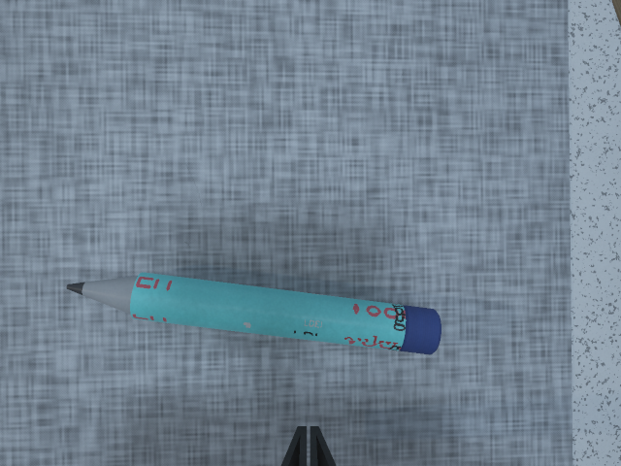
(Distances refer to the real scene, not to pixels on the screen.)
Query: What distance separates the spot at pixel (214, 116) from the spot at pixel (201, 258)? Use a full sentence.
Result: A string stretched from the spot at pixel (214, 116) to the spot at pixel (201, 258) would measure 4.7 cm.
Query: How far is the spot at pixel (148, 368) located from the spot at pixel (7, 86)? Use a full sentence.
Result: The direct distance between the spot at pixel (148, 368) and the spot at pixel (7, 86) works out to 10.2 cm.
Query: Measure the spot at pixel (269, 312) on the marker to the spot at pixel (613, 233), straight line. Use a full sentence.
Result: The 3D distance between the spot at pixel (269, 312) on the marker and the spot at pixel (613, 233) comes to 12.2 cm.
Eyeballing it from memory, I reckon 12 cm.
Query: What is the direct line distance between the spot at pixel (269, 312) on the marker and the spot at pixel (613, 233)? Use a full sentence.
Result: Going straight from the spot at pixel (269, 312) on the marker to the spot at pixel (613, 233) covers 12.2 cm.
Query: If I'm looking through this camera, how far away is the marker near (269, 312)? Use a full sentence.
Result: Relative to the camera, the marker near (269, 312) sits at a depth of 13.6 cm.
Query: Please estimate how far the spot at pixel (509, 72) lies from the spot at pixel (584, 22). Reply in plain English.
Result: Straight-line distance, the spot at pixel (509, 72) to the spot at pixel (584, 22): 3.2 cm.
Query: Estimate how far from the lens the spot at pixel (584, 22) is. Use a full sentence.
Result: The spot at pixel (584, 22) is at a depth of 15.7 cm.
